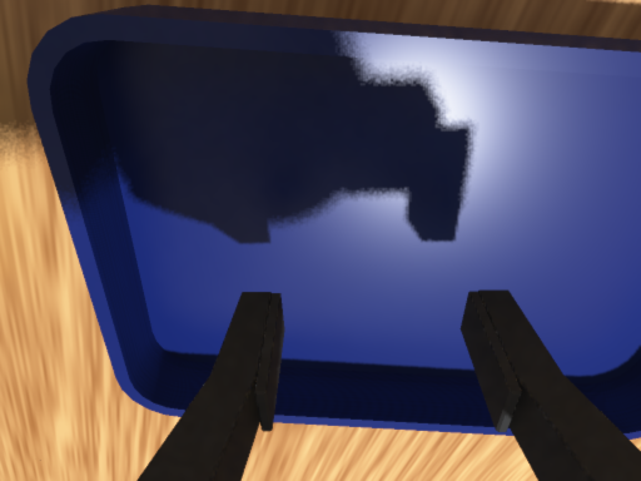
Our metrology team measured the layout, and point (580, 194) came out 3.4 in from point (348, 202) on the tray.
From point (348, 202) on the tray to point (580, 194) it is 3.4 in.
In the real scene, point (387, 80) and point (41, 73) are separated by 3.9 in, point to point.
